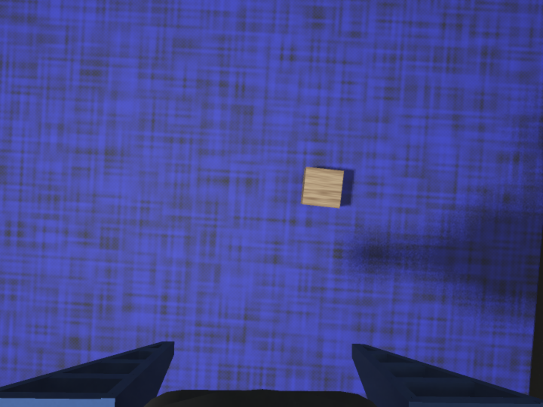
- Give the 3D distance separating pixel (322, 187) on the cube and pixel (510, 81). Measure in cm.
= 18.9
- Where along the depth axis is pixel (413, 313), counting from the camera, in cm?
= 37.4
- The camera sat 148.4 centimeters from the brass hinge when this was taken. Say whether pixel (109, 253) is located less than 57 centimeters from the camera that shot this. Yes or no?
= Yes
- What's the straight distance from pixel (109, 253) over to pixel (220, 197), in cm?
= 11
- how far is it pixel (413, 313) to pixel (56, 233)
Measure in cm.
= 32
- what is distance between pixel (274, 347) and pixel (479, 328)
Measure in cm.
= 17.8
